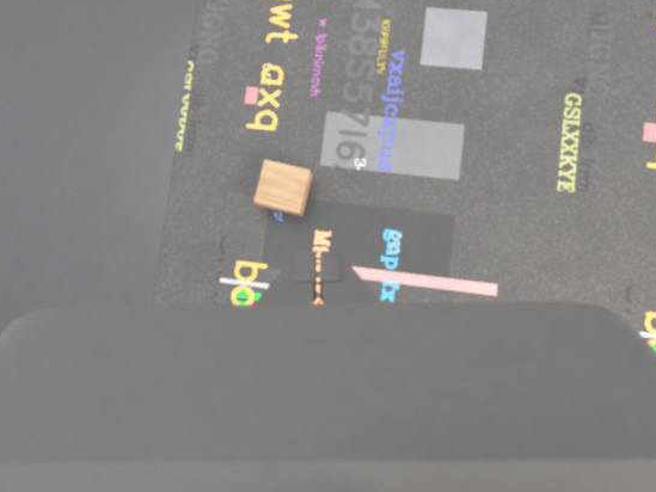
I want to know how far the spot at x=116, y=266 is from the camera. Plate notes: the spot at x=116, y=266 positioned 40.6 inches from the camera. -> 40.6 inches
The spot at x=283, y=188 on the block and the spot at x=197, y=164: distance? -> around 3 inches
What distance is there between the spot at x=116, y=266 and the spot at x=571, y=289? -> around 37.3 inches
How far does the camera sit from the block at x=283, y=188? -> around 13 inches
